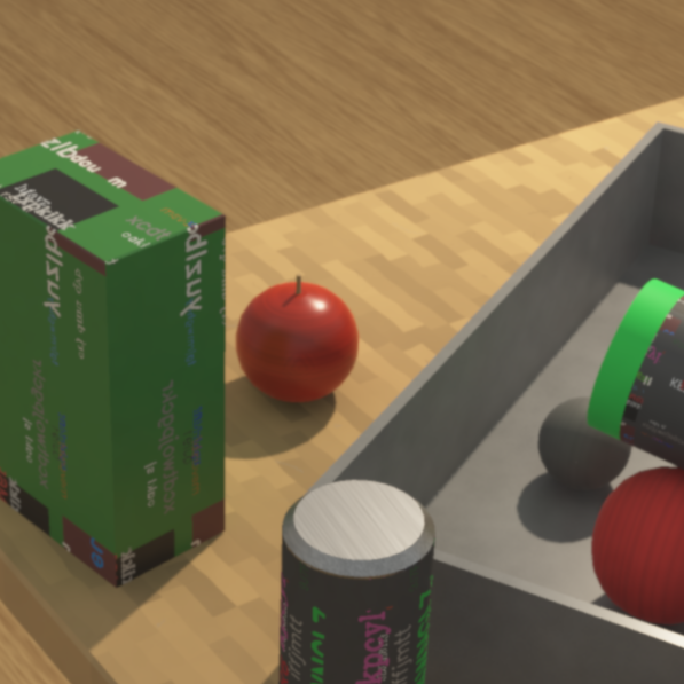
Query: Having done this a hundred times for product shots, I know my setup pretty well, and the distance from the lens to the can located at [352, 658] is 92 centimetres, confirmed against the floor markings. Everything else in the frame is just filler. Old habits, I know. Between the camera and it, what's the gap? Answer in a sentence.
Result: That's given as 92 centimetres.
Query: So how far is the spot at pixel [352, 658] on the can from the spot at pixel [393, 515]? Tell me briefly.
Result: Straight line: 6.6 centimetres.
